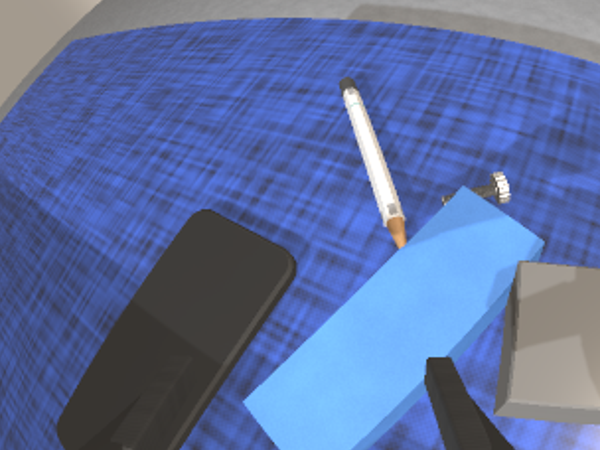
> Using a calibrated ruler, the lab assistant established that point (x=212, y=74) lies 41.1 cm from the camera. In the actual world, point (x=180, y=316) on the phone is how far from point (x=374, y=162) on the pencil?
15.5 cm
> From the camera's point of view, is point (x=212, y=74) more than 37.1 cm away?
yes
